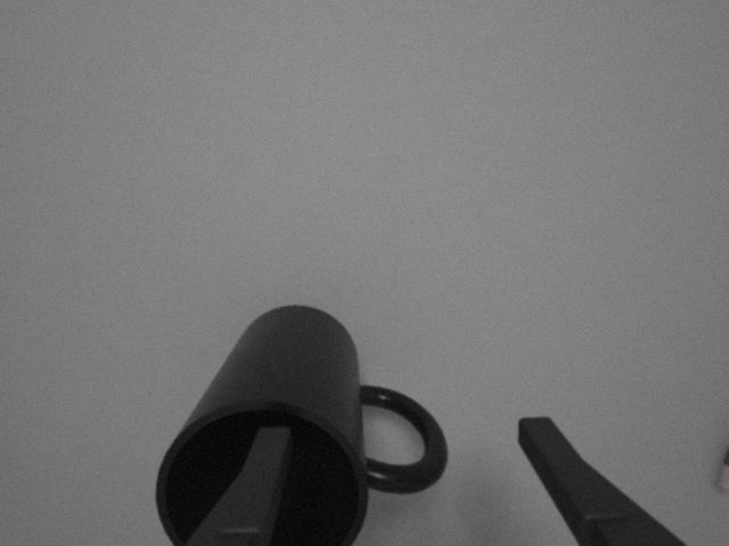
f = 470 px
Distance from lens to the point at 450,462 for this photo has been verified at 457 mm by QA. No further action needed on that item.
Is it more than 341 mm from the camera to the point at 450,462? yes
